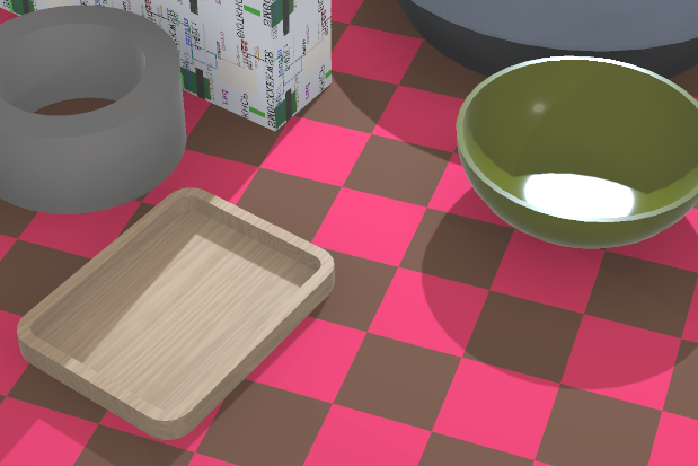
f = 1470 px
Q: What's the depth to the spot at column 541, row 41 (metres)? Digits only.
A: 0.817
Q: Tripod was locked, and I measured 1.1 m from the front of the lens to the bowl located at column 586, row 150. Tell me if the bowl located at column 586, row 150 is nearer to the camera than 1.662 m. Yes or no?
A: yes
